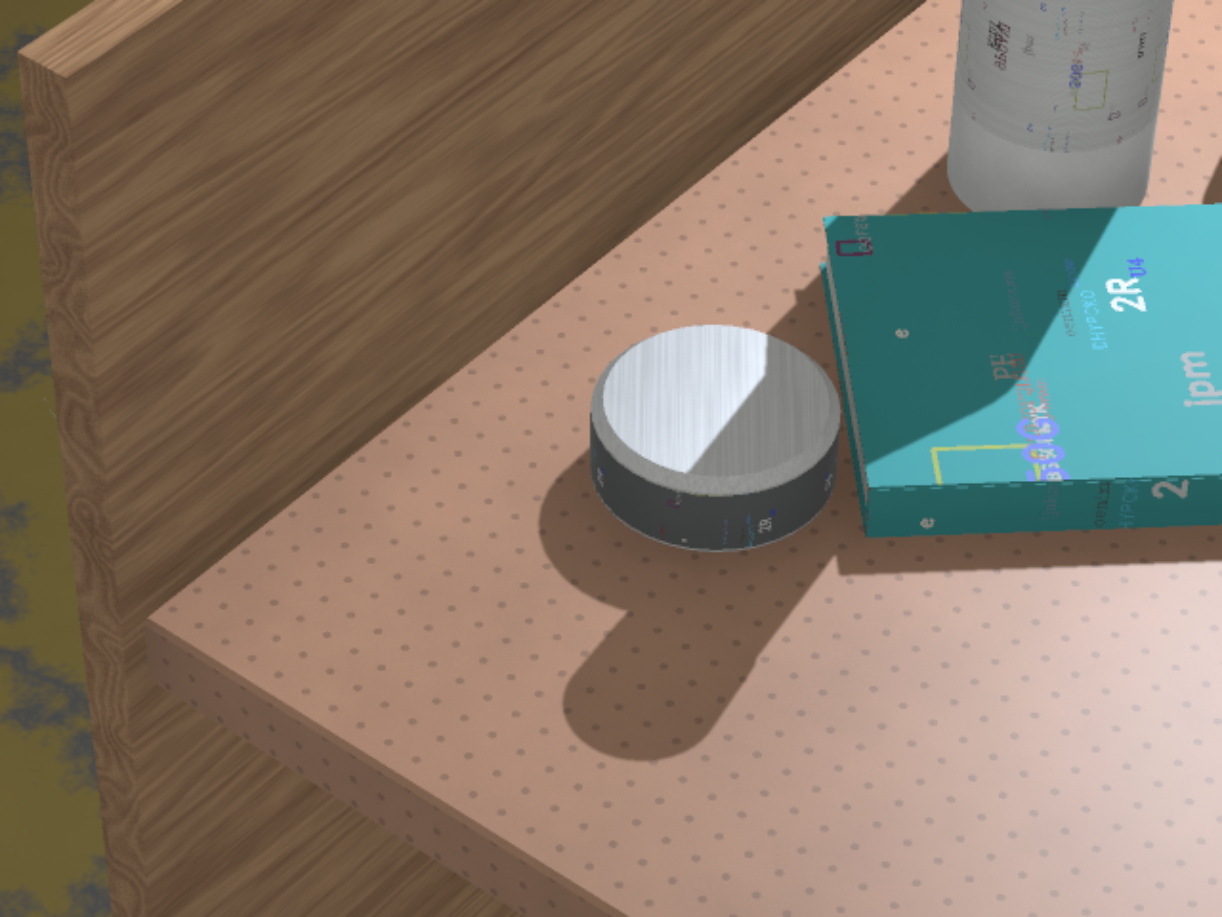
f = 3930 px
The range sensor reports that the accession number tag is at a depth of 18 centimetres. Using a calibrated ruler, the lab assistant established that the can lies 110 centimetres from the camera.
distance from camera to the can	110 centimetres
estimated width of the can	7 centimetres
